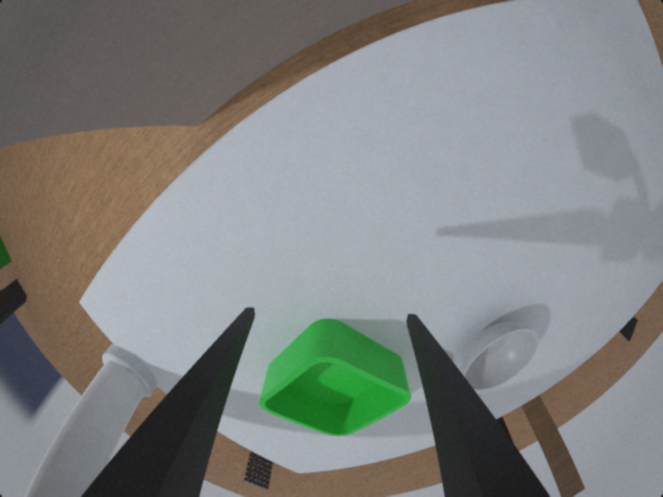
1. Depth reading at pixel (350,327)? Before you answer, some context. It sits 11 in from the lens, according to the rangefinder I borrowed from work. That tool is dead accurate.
11 in.
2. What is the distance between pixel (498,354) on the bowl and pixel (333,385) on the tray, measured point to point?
Roughly 9.6 in.
